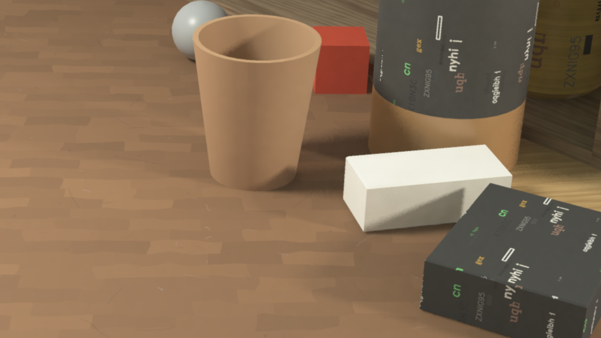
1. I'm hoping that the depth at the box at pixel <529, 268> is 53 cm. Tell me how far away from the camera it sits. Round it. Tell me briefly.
About 60 cm from the camera.
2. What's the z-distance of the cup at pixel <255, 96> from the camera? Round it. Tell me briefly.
It's roughly 68 cm from the lens.
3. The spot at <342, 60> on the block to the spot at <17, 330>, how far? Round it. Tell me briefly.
Just about 31 cm.
